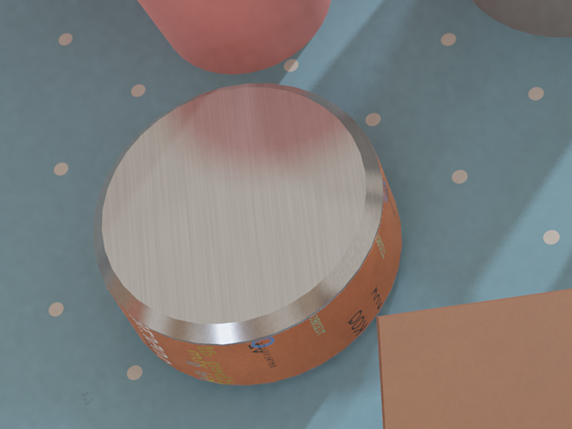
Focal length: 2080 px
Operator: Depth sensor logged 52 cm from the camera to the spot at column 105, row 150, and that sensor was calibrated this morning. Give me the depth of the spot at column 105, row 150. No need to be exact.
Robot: That's given as 52 cm.
